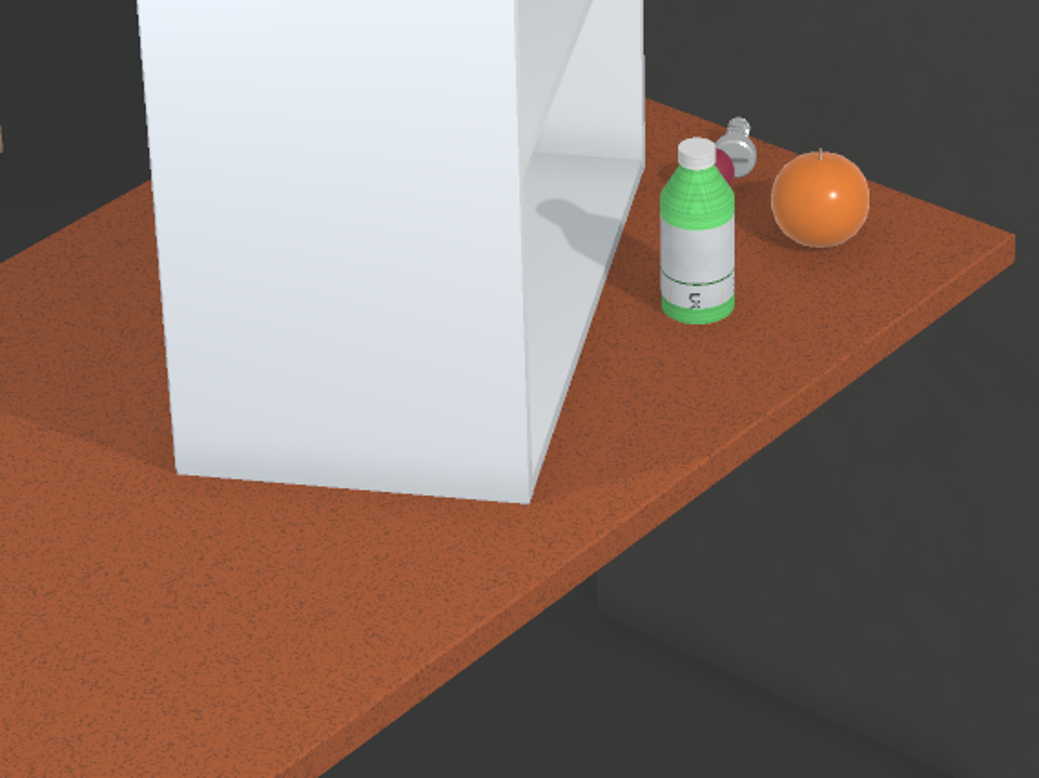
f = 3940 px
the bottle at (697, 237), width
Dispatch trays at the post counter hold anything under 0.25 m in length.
The width of the bottle at (697, 237) is 0.06 m.
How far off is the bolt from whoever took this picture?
Along the camera's viewing axis, the bolt is 3.42 m out.
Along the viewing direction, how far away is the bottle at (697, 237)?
The depth of the bottle at (697, 237) is 3.19 m.
